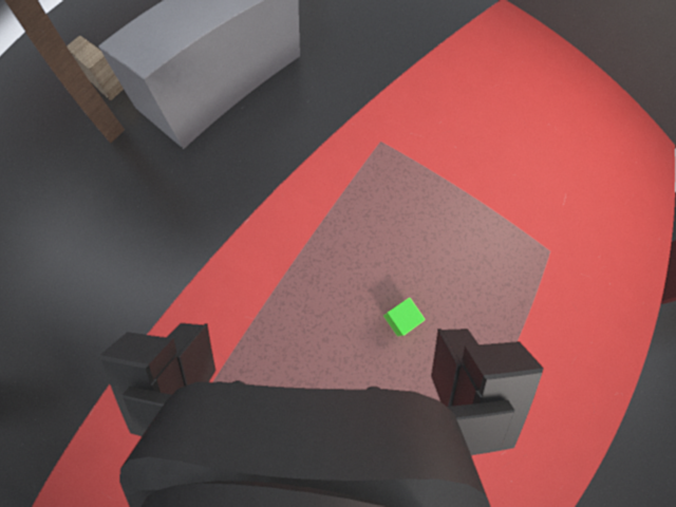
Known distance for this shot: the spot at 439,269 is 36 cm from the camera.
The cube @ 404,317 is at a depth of 32 cm.
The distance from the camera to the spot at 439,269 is 36 cm.
